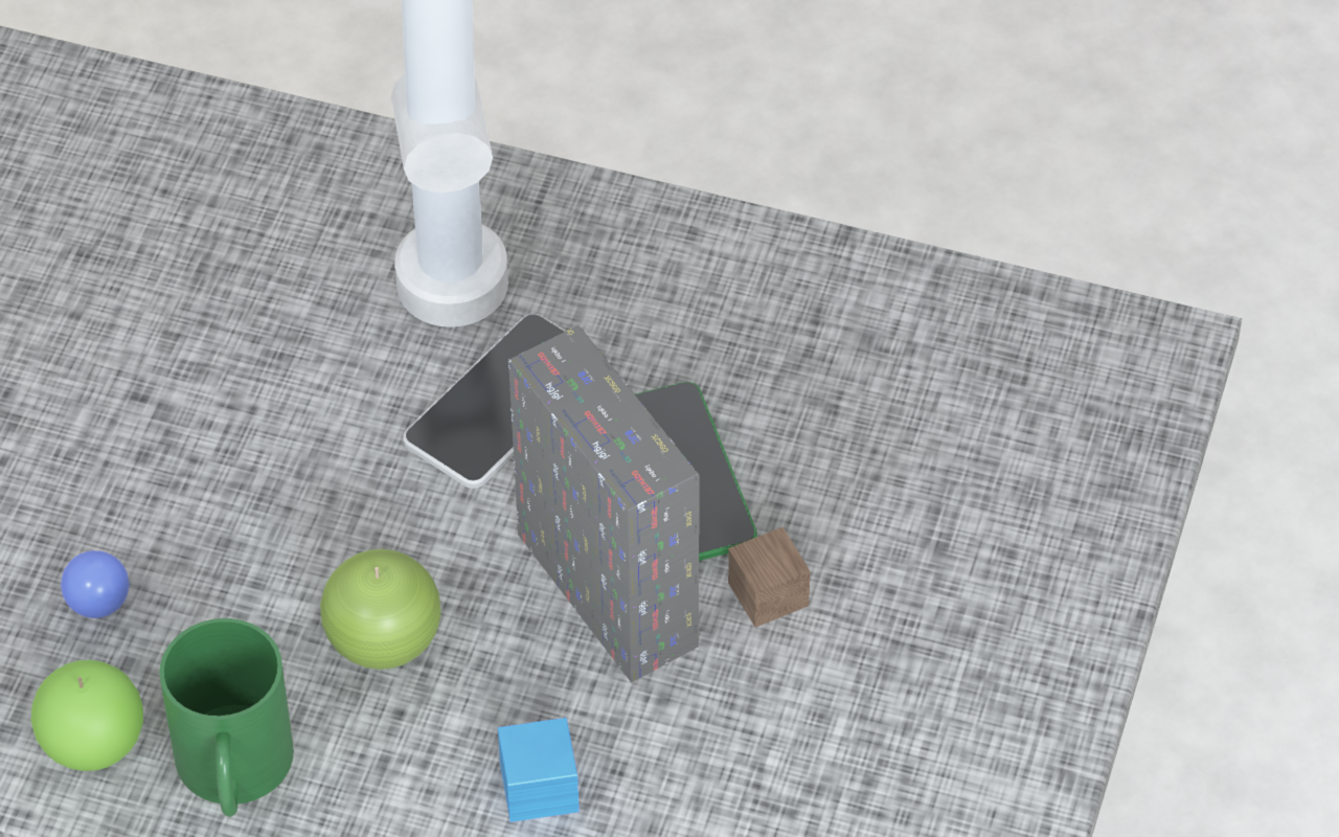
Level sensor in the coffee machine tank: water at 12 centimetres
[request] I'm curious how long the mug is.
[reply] 13 centimetres
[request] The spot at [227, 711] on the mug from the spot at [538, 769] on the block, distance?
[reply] 23 centimetres
